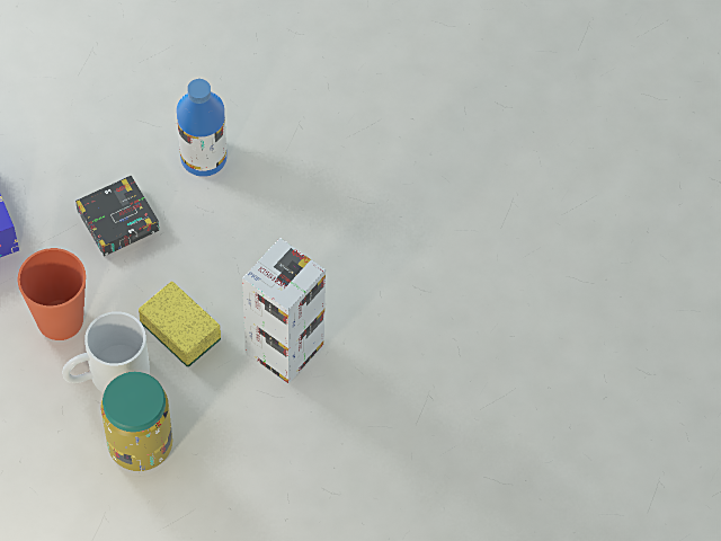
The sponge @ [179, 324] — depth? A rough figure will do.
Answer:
About 2.9 m.
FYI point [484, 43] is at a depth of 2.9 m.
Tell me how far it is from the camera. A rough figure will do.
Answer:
2.9 m.
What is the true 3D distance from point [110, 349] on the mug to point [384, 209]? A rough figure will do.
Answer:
About 0.4 m.
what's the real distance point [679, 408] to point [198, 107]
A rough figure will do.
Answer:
About 0.7 m.
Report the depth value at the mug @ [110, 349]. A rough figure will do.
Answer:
About 2.7 m.
